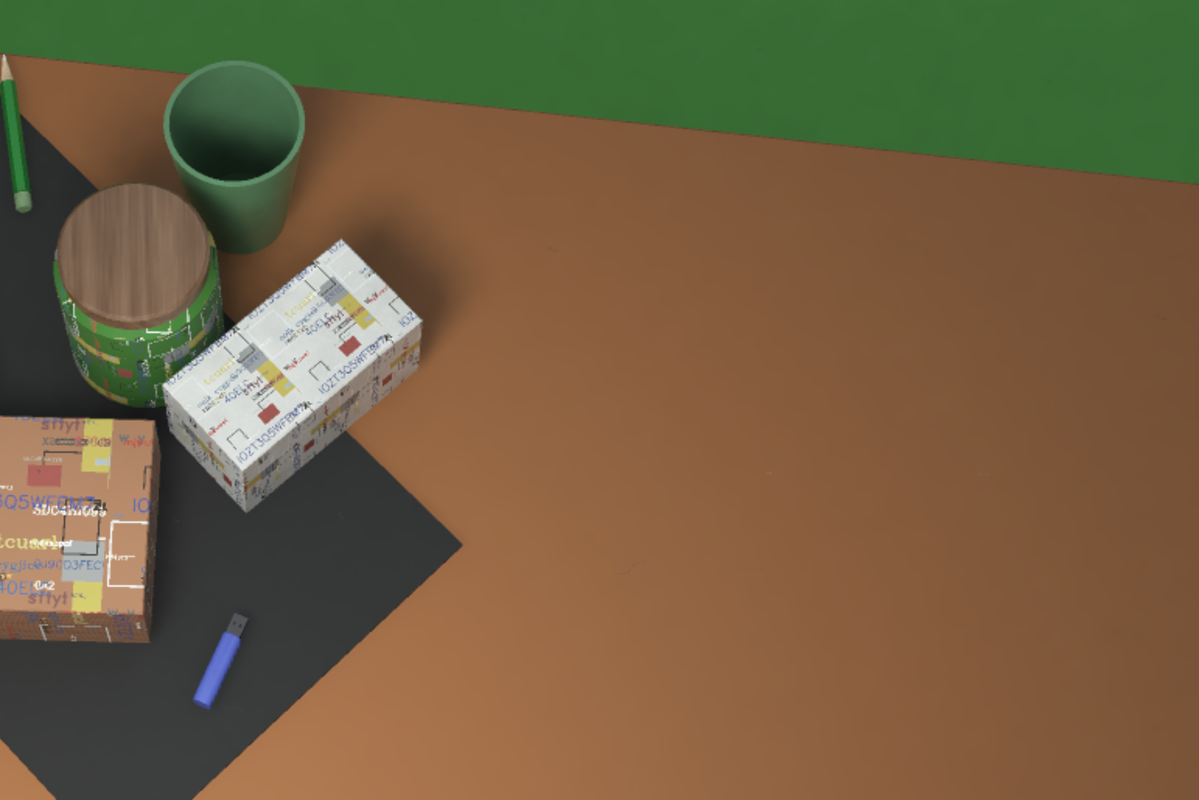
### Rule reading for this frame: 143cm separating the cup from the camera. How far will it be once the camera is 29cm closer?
Going by the figure you gave, it's 114cm.

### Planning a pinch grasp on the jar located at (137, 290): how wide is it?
The span of the jar located at (137, 290) from edge to edge is 8cm.

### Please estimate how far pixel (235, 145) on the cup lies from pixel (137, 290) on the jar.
Measured point to point, pixel (235, 145) on the cup and pixel (137, 290) on the jar are 17cm apart.

